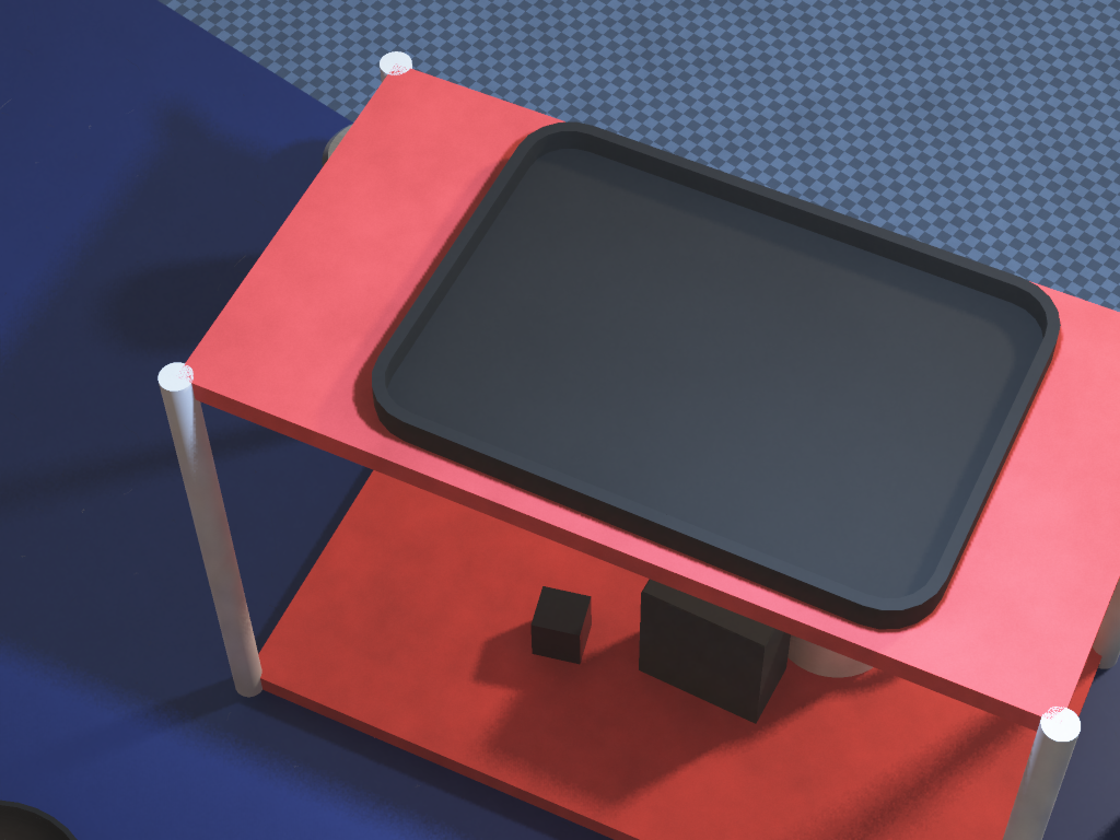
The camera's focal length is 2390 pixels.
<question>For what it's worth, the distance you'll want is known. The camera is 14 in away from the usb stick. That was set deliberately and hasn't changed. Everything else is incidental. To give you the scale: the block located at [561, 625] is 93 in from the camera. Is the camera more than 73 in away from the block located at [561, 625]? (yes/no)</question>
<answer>Yes.</answer>
